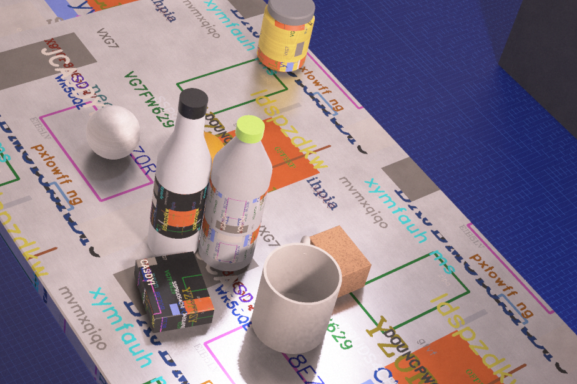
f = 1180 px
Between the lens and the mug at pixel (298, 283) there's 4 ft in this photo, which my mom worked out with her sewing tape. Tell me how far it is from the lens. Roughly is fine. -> 4 ft.
